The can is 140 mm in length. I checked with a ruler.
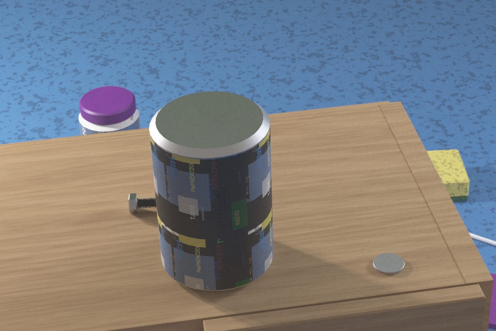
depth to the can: 773 mm
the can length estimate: 140 mm
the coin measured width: 22 mm
